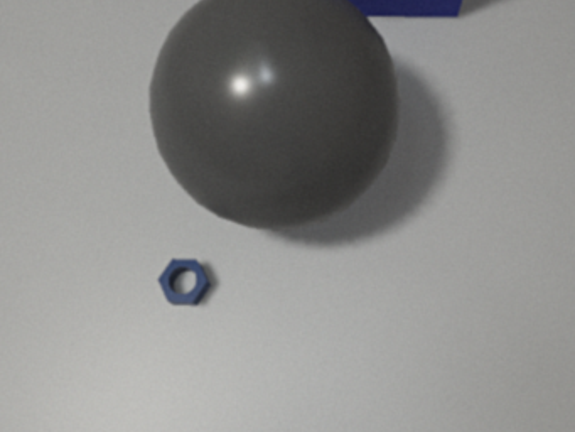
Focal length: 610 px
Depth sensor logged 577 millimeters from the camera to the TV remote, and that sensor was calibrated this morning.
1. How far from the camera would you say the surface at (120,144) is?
~203 millimeters
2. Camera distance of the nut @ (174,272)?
~182 millimeters
